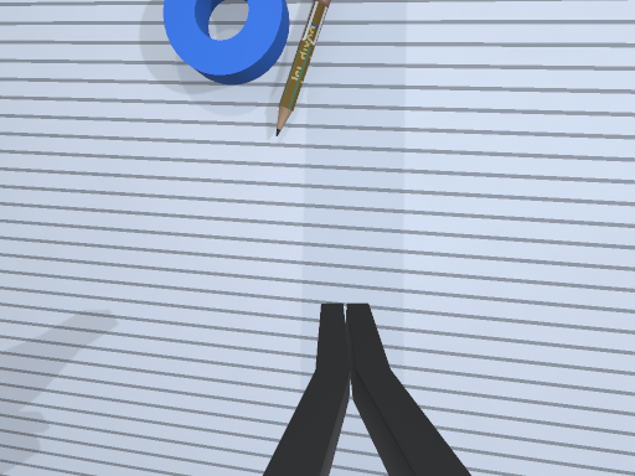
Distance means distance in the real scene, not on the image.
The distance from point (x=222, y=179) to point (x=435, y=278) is 15 centimetres.
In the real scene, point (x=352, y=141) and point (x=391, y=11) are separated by 8 centimetres, point to point.
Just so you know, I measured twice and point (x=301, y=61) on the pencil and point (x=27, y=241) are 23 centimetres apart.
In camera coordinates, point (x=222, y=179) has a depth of 25 centimetres.
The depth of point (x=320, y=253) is 25 centimetres.
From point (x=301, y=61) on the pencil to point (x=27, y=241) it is 23 centimetres.
